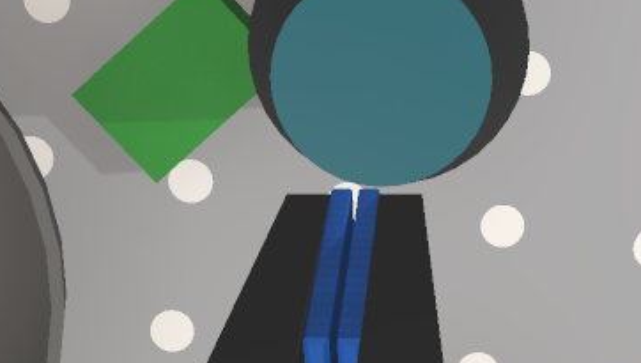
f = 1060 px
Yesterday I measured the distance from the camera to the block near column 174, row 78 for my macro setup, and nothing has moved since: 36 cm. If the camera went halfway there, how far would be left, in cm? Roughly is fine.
That comes to 18 cm.
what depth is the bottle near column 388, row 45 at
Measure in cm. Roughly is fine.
It's 19 cm away.
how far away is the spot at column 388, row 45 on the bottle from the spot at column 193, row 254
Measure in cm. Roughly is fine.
It comes to 22 cm.
